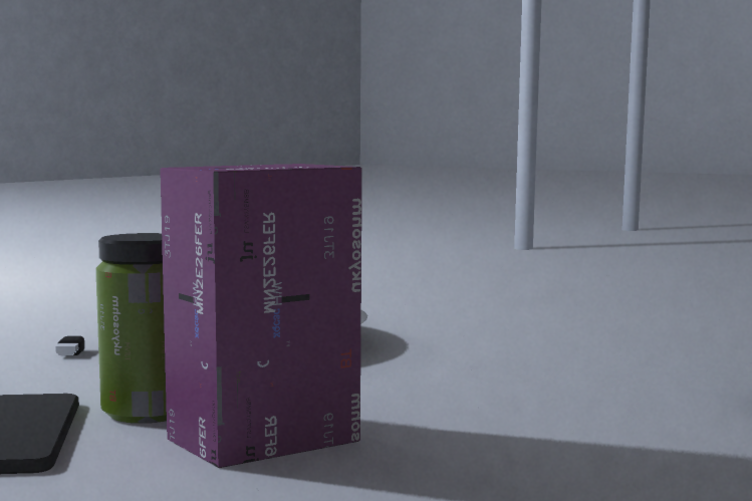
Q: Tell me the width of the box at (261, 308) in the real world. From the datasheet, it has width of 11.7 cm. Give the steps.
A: Physical span = 11.7 cm, as given
There's nothing to calculate: the width is 11.7 cm.
